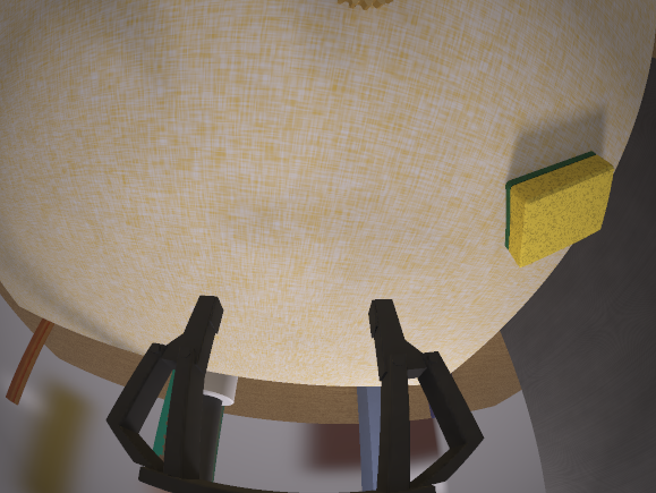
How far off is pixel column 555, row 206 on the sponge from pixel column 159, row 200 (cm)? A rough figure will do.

28 cm.

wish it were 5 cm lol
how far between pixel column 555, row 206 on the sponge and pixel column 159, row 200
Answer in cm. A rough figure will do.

28 cm.

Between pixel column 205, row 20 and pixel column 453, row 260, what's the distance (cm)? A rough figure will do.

24 cm.

